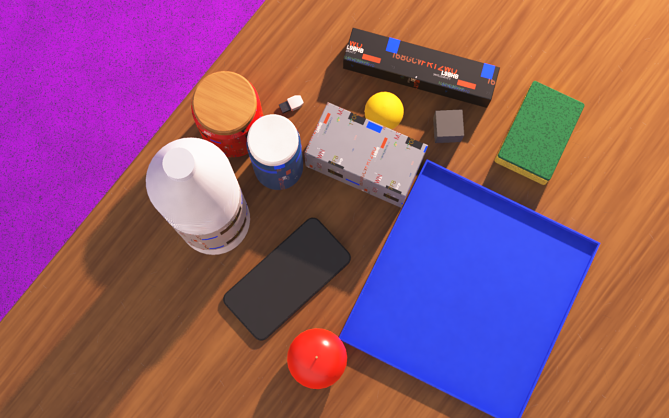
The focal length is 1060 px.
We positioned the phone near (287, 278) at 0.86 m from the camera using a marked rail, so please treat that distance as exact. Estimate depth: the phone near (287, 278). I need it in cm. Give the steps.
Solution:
Depth = 86.0 cm, as given
There's nothing to calculate: the depth is 86.0 cm.
